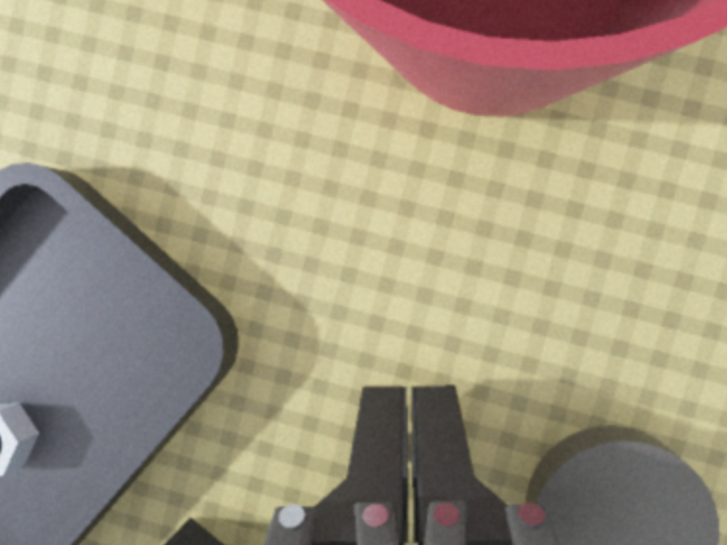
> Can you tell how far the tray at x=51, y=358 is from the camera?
about 165 mm
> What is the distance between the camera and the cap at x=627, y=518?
about 136 mm
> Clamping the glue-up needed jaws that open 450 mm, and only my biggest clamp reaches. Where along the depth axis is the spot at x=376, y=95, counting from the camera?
about 155 mm
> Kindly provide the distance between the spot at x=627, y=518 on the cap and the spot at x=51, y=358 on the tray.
about 145 mm
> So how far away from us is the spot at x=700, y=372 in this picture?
about 146 mm
